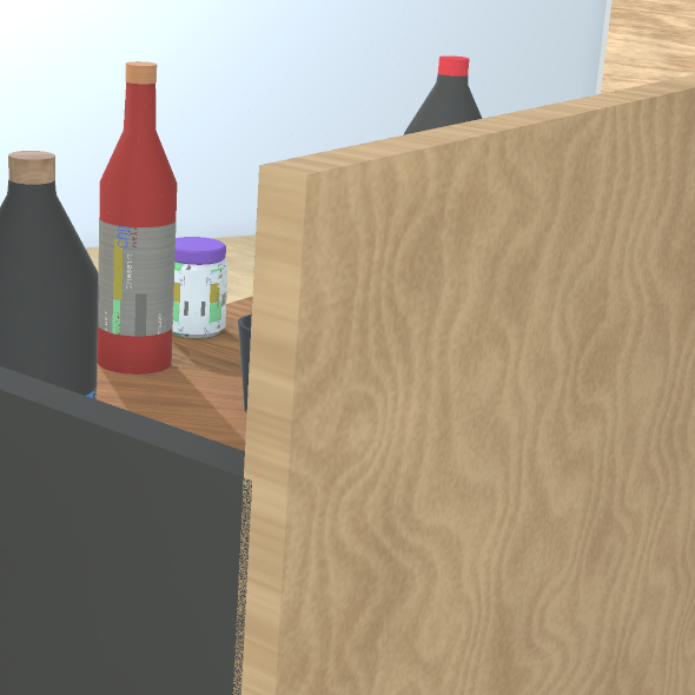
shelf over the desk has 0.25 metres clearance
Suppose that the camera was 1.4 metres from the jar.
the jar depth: 1.4 metres
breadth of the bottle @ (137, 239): 0.06 metres
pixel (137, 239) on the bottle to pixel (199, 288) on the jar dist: 0.14 metres
